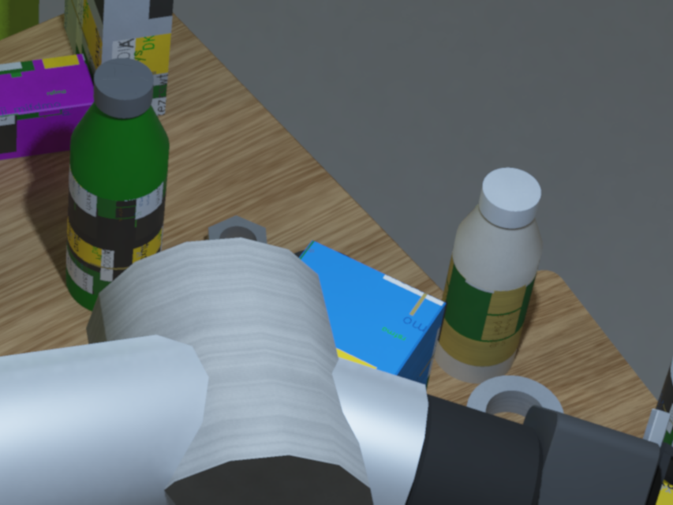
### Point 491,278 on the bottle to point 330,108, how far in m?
about 1.317 metres

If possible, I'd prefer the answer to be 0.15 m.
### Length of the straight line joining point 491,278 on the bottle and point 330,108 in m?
about 1.317 metres

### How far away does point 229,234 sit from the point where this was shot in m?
about 1.346 metres

